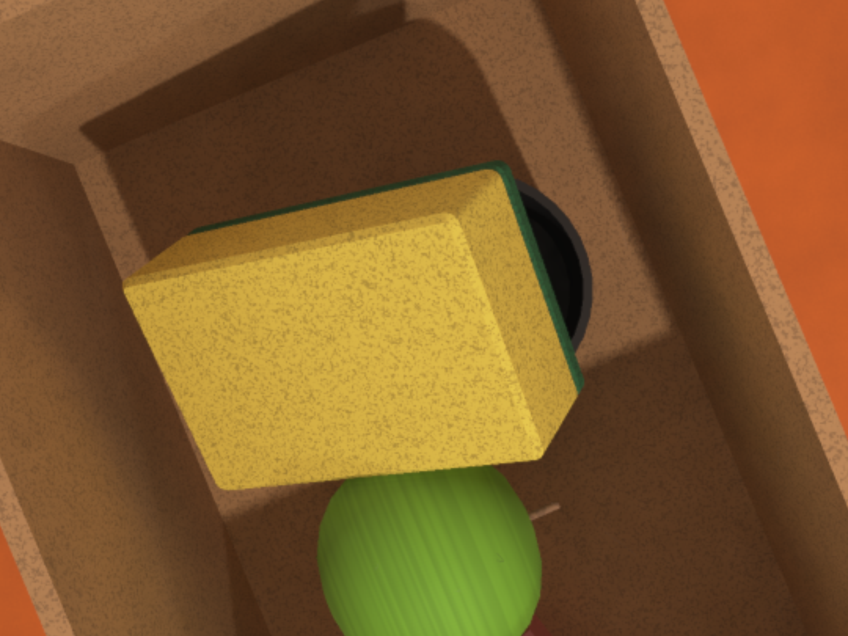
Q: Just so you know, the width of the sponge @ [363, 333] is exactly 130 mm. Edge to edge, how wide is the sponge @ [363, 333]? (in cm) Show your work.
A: Actual size = 13.0 cm, as given
So the width is 13.0 cm.
